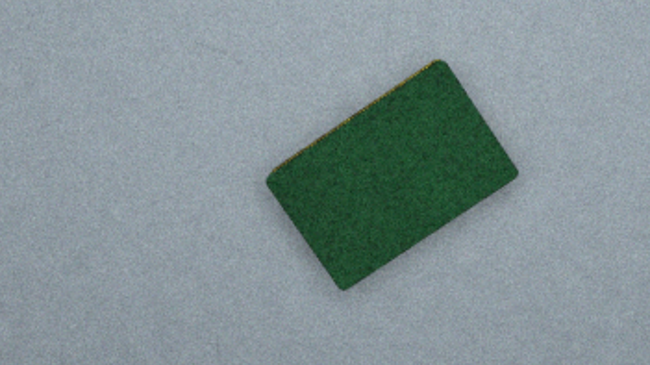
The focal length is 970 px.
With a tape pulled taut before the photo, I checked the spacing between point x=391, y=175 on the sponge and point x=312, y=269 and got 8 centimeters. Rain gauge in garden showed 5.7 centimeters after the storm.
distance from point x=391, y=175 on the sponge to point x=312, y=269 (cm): 8
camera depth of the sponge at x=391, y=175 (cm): 49.5
